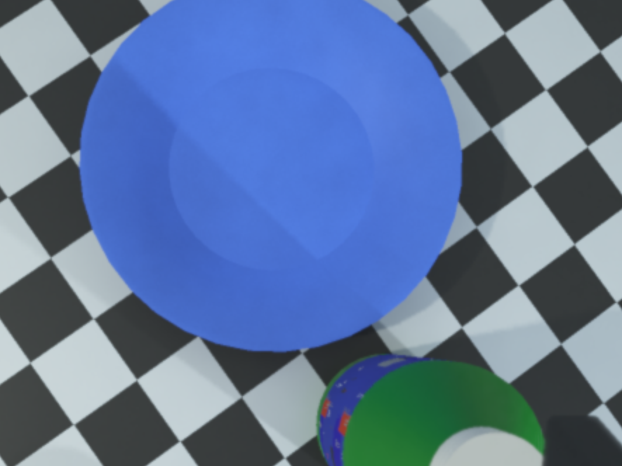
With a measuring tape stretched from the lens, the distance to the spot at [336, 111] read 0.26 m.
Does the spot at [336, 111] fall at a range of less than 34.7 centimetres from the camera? Yes.
